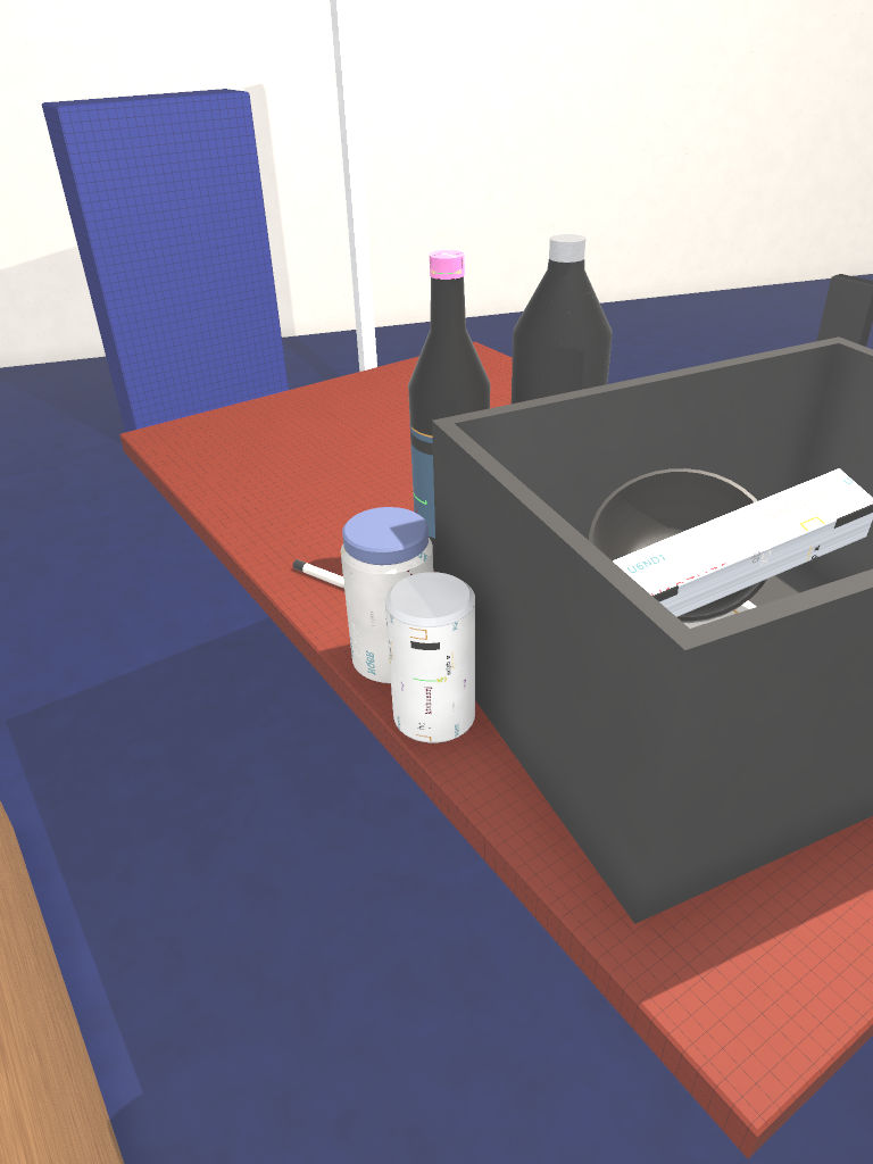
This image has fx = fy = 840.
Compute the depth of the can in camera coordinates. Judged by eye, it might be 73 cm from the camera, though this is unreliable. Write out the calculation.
Real size ~ 6.3 cm
Edge pixels: (389, 657), (474, 657)
Apparent size = 474 - 389 = 85 px
Distance from the camera = focal length * real size / apparent size = 840 * 6.3 / 85 = 62.3 cm
